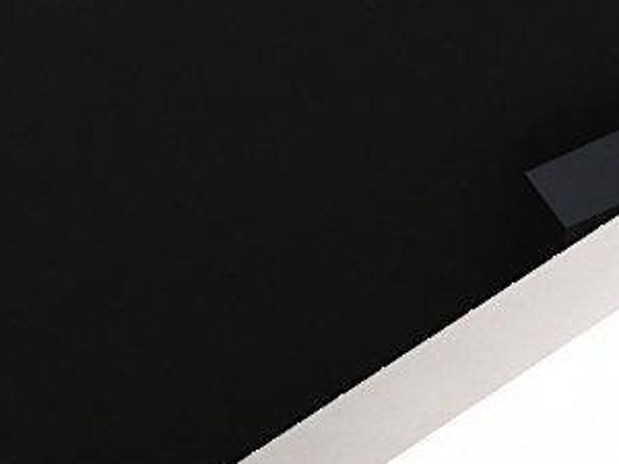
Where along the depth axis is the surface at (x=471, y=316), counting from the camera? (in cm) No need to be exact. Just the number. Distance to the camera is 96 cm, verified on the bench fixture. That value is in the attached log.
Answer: 96
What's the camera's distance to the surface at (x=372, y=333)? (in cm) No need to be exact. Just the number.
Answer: 139
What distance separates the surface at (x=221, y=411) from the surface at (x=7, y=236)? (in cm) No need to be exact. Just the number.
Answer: 16
